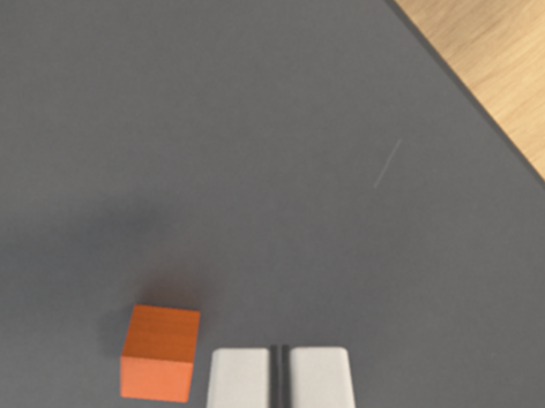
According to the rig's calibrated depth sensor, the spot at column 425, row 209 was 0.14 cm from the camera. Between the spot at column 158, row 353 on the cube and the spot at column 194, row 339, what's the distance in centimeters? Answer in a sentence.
It comes to 1.8 cm.
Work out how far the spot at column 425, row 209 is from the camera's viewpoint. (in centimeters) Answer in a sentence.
0.14 cm can't be right. It looks like about 20.7 cm.
